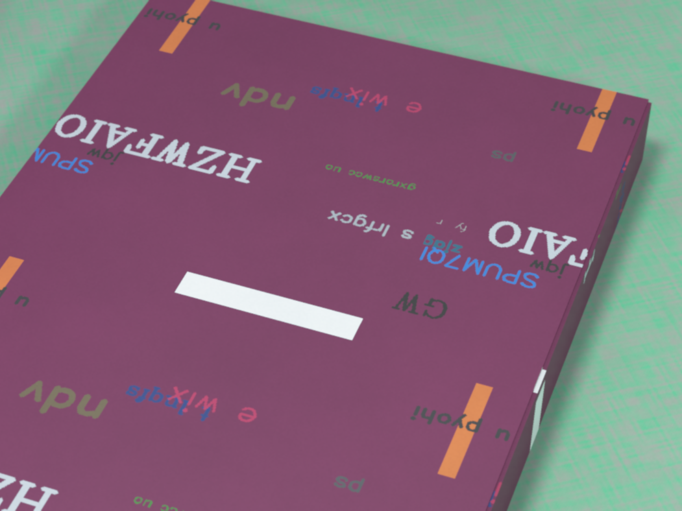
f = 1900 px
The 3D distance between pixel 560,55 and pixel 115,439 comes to 9 in.
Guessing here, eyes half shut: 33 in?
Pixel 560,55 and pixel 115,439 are 9 in apart.
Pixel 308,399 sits 18 in from the camera.
